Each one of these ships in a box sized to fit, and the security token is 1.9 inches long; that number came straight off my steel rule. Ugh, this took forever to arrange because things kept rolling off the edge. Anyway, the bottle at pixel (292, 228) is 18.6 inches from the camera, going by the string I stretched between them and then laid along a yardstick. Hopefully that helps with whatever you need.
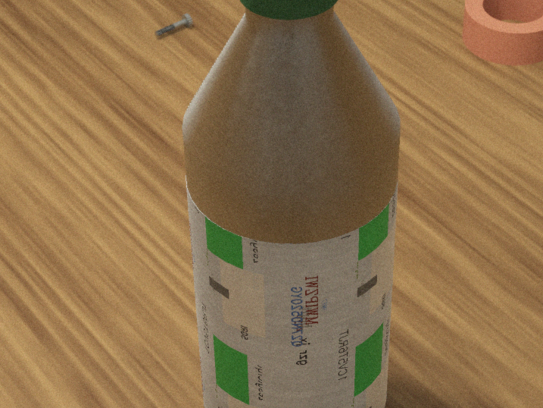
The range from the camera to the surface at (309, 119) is 18 inches.
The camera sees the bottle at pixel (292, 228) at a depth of 18.6 inches.
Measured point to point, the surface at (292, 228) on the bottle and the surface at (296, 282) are 1 inch apart.
